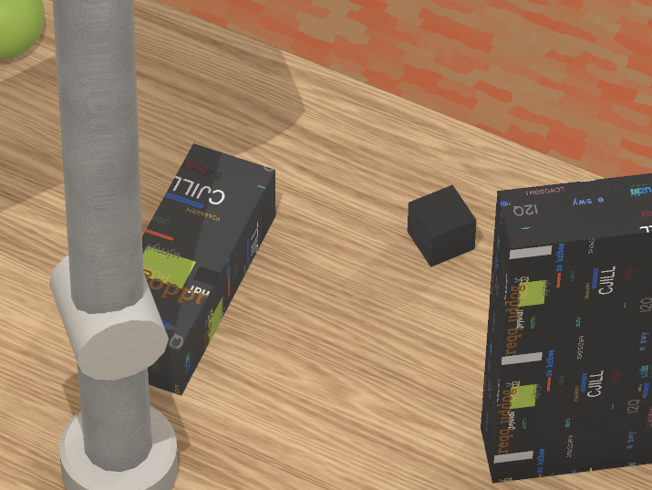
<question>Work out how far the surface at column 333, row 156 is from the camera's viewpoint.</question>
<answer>281 centimeters</answer>
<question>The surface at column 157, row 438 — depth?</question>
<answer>261 centimeters</answer>
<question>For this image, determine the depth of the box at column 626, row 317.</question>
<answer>249 centimeters</answer>
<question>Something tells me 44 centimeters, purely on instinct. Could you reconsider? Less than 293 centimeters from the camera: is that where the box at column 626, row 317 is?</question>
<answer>yes</answer>
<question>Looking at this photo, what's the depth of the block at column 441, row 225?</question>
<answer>272 centimeters</answer>
